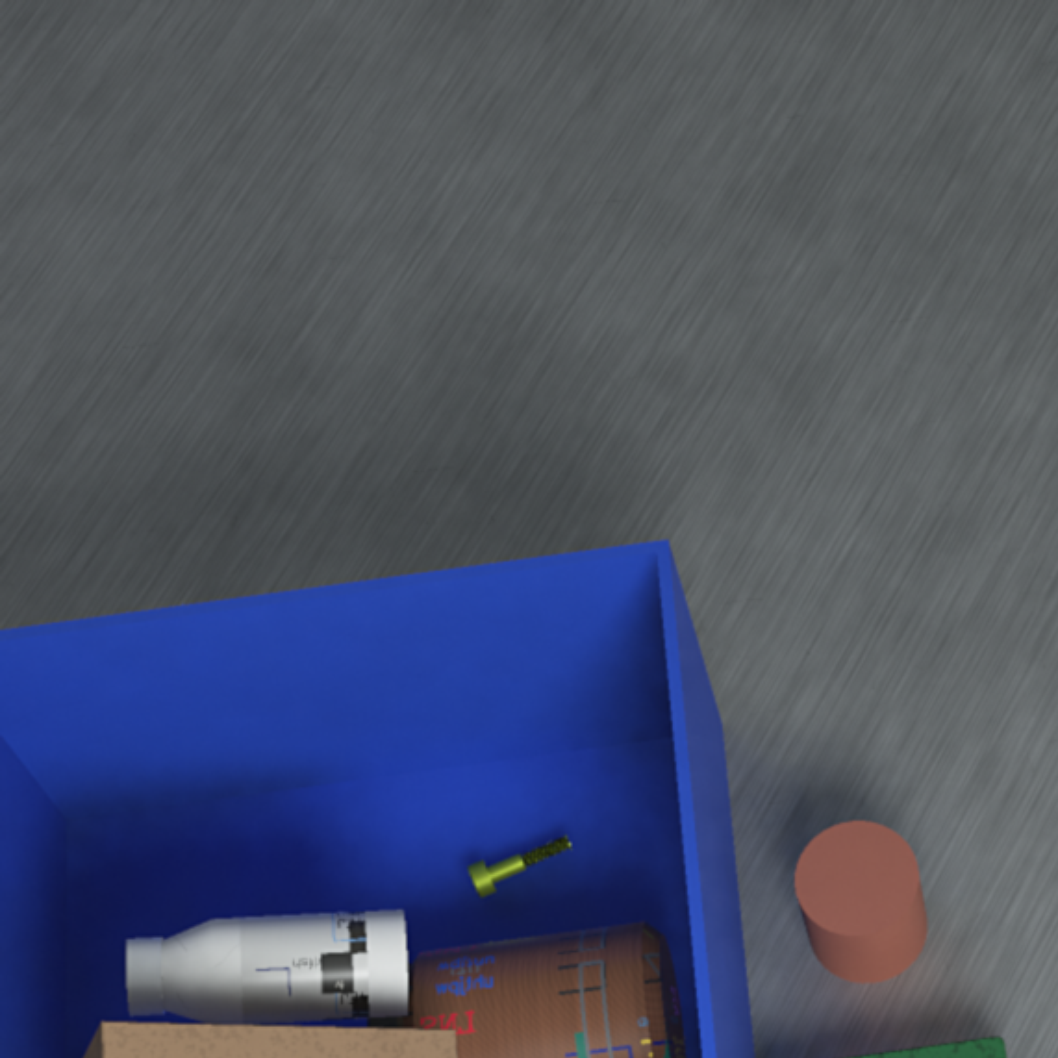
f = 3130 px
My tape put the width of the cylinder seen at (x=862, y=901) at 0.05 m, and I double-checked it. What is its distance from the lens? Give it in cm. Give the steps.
Physical size = 5.0 cm, as given
Edges: (802, 917), (919, 888)
Apparent size = √((919 - 802)² + (917 - 888)²) = 121 px
Depth = focal length · physical size / apparent size = 3130 · 5.0 / 121 = 129.3 cm
